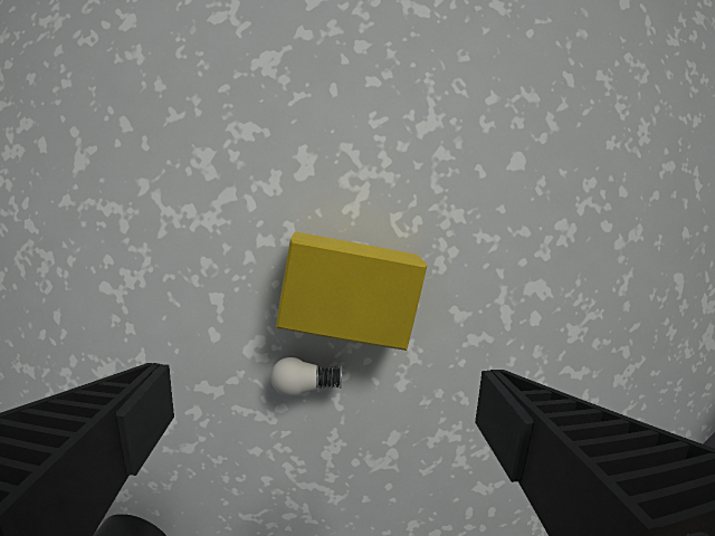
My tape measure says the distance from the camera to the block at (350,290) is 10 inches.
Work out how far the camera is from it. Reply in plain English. The camera is 10 inches from the block at (350,290).
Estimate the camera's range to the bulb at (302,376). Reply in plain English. That's 10.9 inches.
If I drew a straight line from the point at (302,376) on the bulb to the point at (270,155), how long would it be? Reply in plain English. 5.3 inches
